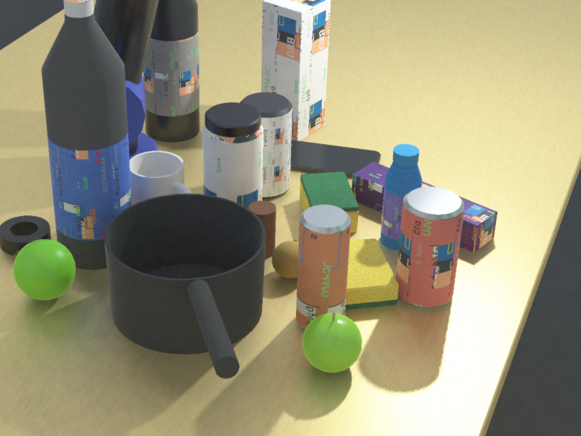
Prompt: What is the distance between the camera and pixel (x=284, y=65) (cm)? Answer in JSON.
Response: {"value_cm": 156}

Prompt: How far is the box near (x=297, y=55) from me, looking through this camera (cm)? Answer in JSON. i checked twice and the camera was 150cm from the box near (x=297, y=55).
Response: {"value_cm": 150}

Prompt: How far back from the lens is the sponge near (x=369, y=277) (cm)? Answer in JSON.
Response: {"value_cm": 125}

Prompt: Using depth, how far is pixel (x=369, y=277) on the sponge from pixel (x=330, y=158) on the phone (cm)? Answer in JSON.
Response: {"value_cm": 30}

